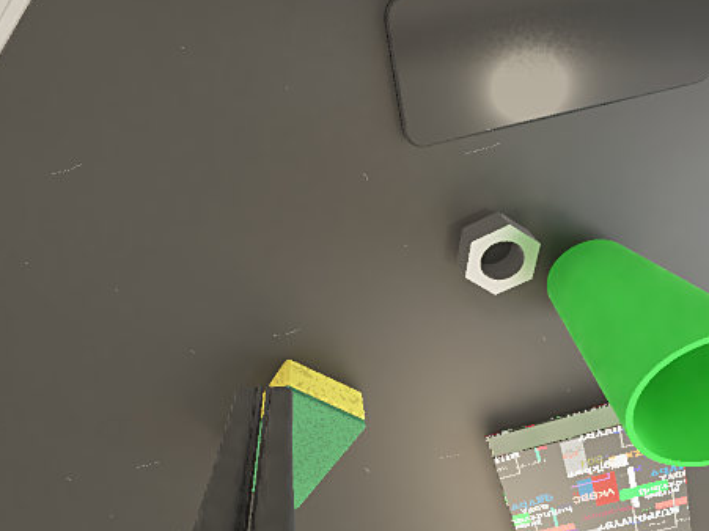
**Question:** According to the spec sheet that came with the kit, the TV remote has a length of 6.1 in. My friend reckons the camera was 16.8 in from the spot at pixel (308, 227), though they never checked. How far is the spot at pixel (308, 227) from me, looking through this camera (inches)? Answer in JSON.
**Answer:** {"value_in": 12}

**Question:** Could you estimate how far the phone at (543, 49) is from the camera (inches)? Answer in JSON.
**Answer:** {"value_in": 10.3}

